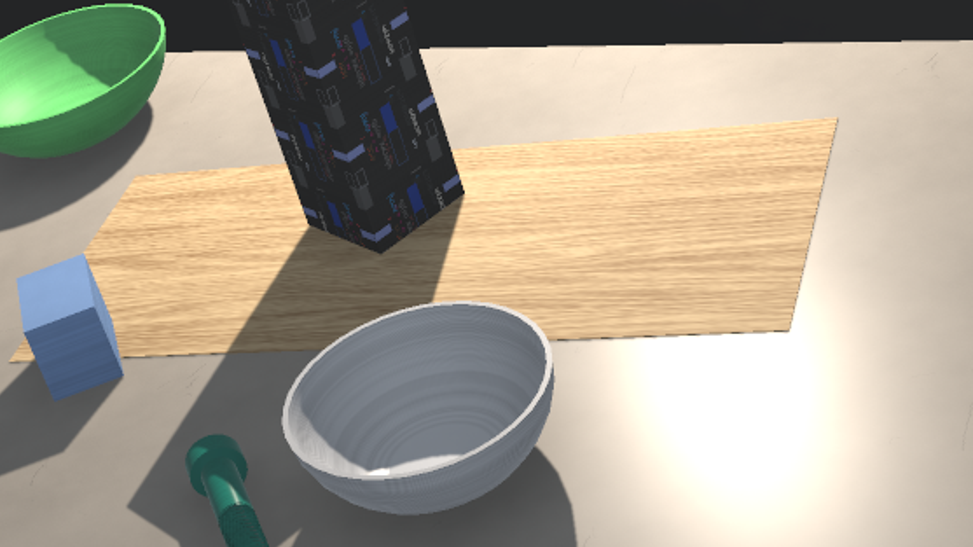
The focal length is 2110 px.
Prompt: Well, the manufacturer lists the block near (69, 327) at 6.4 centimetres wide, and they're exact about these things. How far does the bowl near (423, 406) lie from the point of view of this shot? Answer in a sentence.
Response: The bowl near (423, 406) has a depth from the camera of 142.5 centimetres.

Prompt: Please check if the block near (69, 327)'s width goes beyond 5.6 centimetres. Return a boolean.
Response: True

